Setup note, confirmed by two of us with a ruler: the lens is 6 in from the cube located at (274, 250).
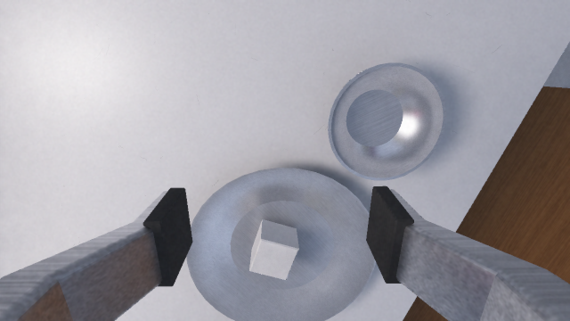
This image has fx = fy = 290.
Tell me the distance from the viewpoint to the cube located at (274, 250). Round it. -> 6 in.
